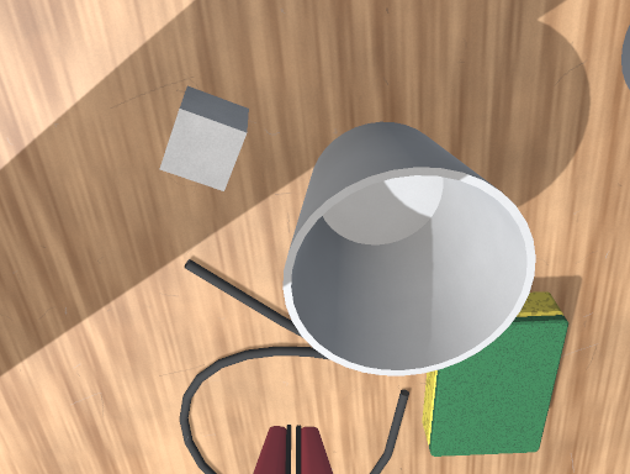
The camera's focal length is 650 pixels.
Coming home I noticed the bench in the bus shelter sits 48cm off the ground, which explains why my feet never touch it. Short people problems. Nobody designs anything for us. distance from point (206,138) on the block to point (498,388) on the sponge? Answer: 19.8cm
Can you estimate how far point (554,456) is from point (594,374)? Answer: 6.8cm
